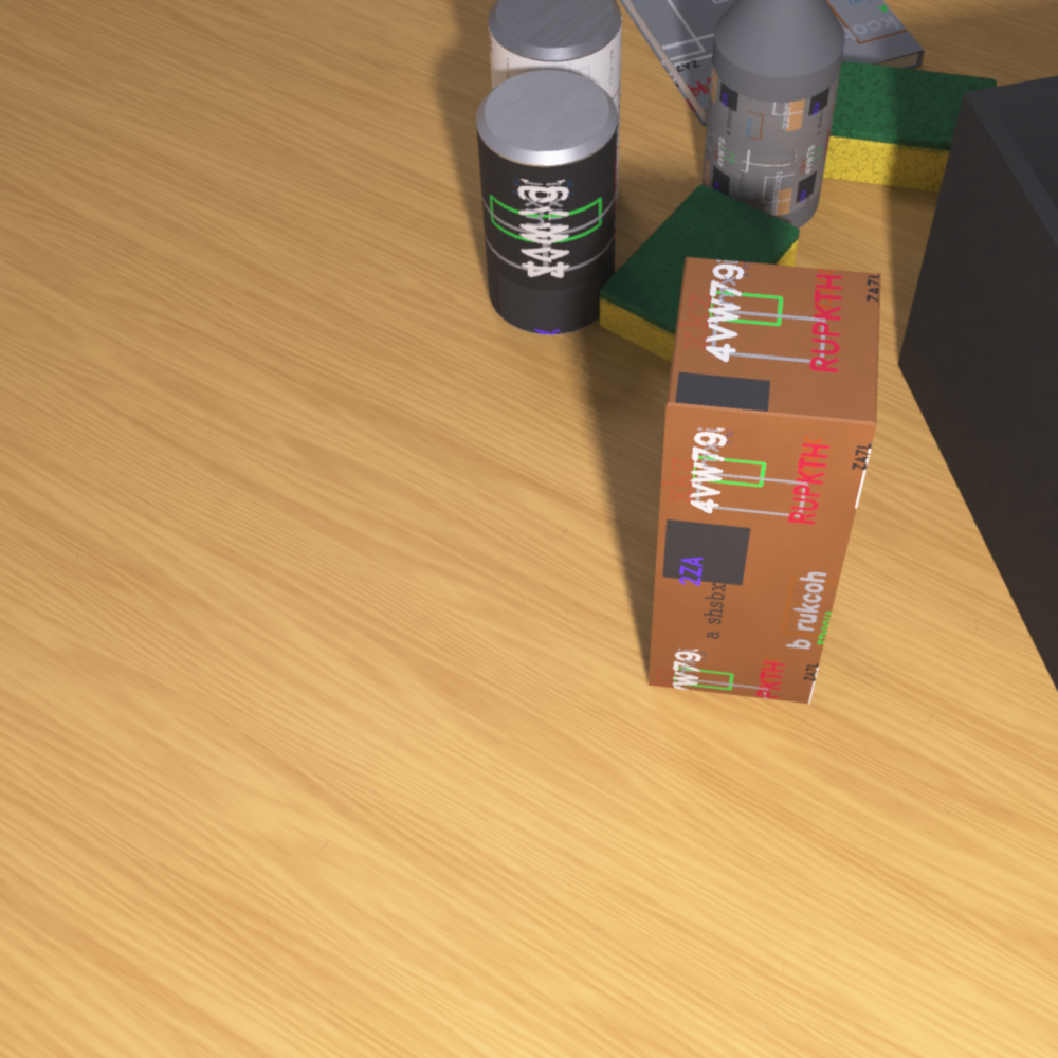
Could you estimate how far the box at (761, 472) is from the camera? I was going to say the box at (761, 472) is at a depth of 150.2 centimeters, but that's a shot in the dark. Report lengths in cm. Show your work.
True size ≈ 7.0 cm
Endpoints: (662, 473), (860, 490)
Apparent size = sqrt((860 - 662)^2 + (490 - 473)^2) = 199 px
Focal length ≈ 1550 px
Depth = focal length * true size / apparent size = 1550 * 7.0 / 199 = 54.5 cm
